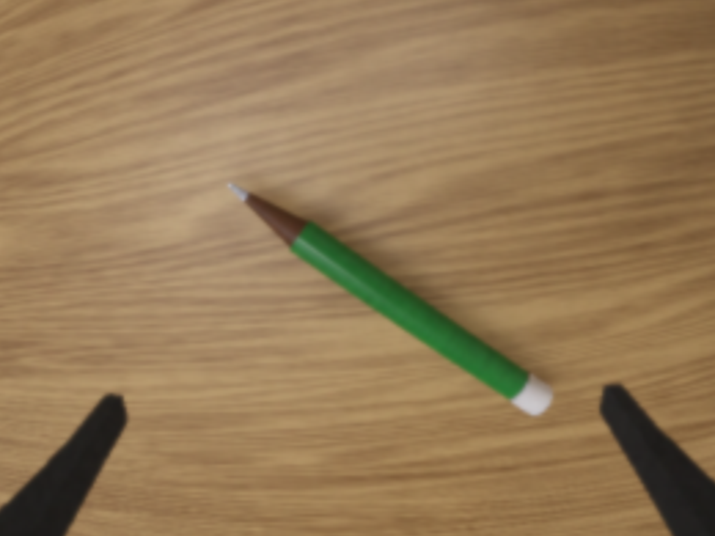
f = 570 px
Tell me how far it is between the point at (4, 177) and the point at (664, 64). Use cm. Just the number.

18.7

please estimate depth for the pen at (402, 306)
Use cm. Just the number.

13.9

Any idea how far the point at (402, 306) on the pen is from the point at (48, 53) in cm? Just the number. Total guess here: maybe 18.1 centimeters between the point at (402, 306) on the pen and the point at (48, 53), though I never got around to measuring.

11.8

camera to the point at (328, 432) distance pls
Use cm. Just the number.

17.1

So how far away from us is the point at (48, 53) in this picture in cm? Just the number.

13.3

